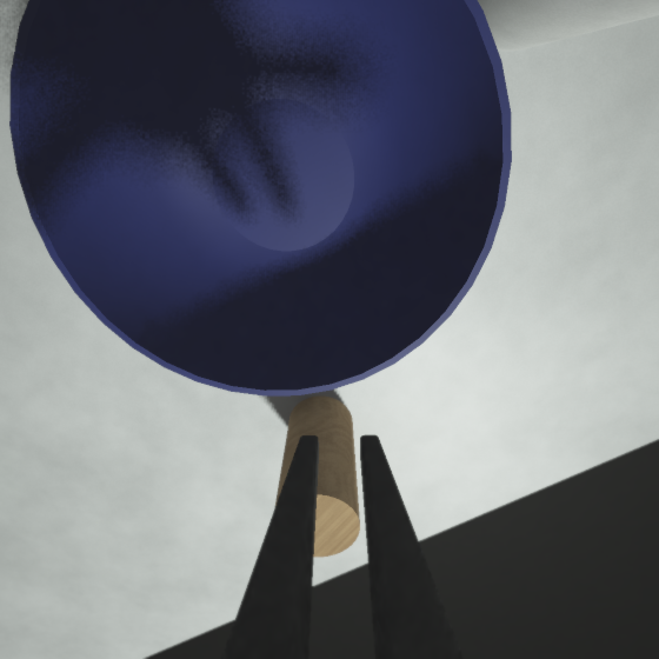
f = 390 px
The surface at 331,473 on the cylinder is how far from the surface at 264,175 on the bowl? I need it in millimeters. around 152 millimetres
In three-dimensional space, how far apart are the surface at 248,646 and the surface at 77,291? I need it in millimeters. around 142 millimetres
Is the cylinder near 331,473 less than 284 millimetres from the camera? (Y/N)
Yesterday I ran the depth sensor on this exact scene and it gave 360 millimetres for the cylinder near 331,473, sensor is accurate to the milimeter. N
